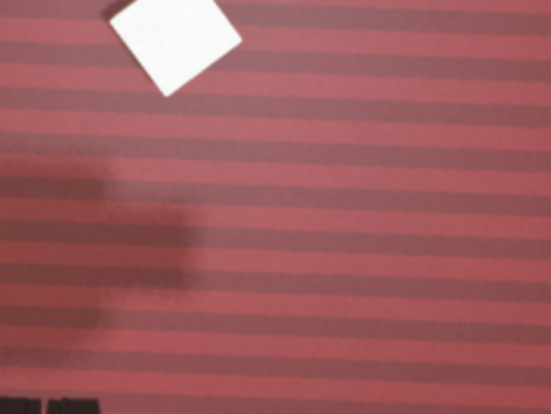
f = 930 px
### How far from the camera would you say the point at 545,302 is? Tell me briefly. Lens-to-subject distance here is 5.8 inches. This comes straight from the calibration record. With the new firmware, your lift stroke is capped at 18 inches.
The camera is 5.8 inches from the point at 545,302.

